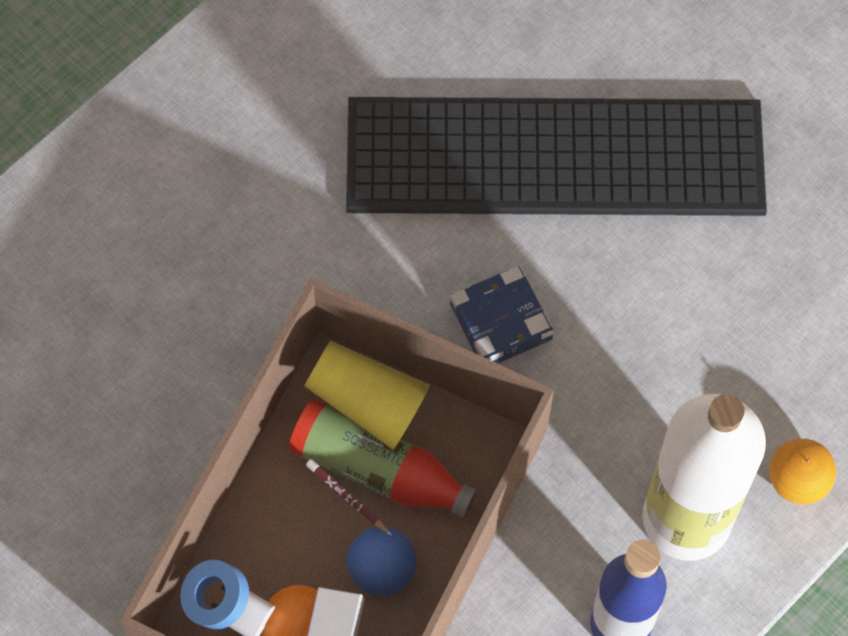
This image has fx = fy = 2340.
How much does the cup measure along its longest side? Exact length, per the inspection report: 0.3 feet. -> 0.3 feet.
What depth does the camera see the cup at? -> 6.4 feet.
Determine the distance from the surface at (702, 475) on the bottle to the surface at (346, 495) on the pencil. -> 1.1 feet.
